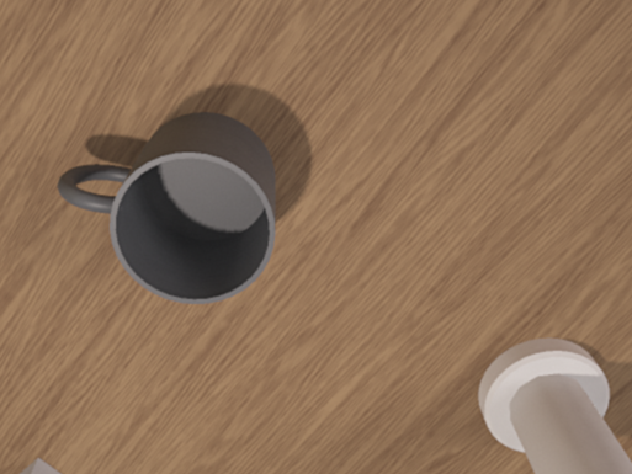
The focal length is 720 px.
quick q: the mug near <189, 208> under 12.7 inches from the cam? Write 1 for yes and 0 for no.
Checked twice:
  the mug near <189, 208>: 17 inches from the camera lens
0
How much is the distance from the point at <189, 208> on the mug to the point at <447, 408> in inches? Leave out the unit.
8.9
